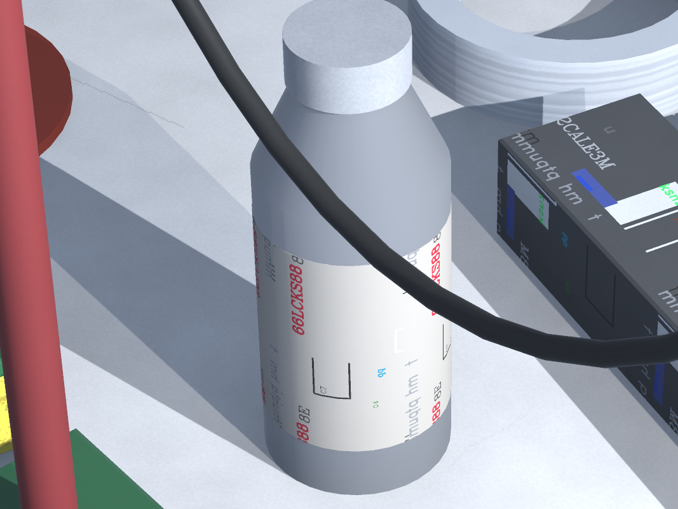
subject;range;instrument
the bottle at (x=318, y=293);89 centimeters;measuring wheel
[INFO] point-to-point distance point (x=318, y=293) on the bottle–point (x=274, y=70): 25.4 centimeters
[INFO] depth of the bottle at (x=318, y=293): 89 centimeters
